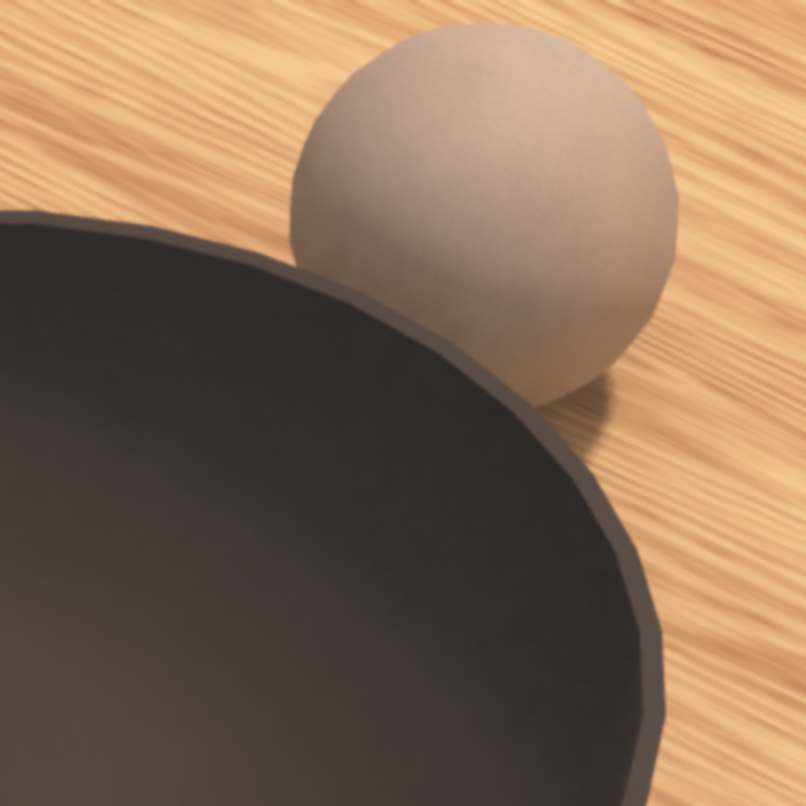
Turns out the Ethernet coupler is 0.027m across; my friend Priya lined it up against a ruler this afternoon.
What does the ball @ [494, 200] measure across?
~0.055m
